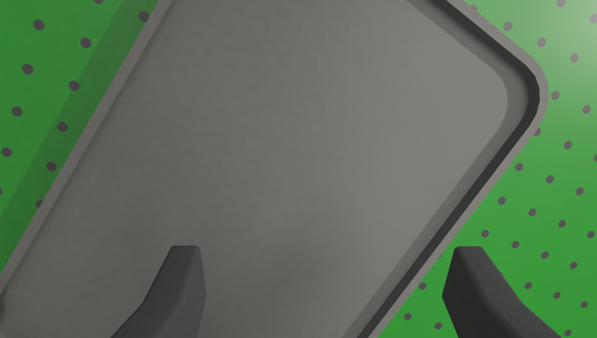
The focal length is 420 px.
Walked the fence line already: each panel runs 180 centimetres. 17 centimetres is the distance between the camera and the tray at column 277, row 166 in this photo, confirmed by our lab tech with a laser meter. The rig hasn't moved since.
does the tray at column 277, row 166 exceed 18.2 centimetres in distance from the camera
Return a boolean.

false

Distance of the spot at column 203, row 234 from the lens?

about 17.4 centimetres

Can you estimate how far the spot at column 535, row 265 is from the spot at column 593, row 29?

about 10.6 centimetres

